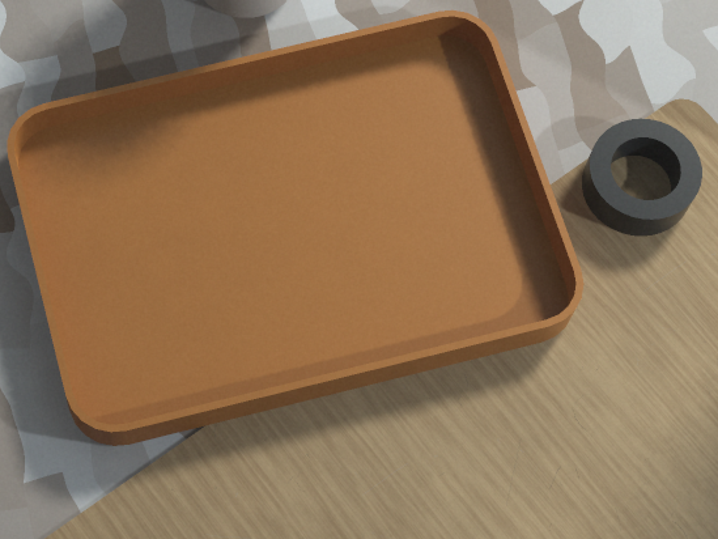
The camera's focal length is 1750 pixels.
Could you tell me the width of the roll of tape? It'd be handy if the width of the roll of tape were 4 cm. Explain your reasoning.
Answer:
Depth: about 80.1 cm
Edges: (592, 148), (689, 206)
Apparent span = sqrt((689 - 592)^2 + (206 - 148)^2) = 113 px
Physical span = depth * apparent span / focal length = 80.1 * 113 / 1750 = 5.2 cm
